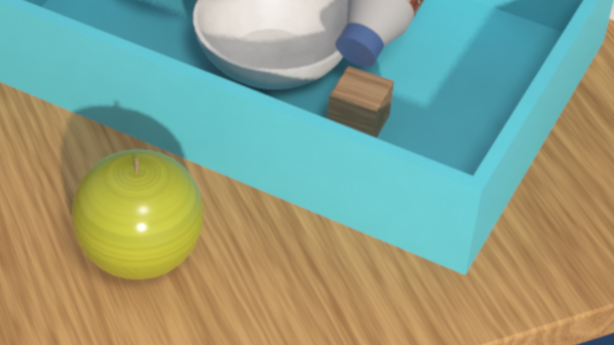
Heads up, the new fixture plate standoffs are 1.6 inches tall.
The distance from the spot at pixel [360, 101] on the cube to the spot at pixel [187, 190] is 6 inches.
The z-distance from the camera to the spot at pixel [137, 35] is 44 inches.
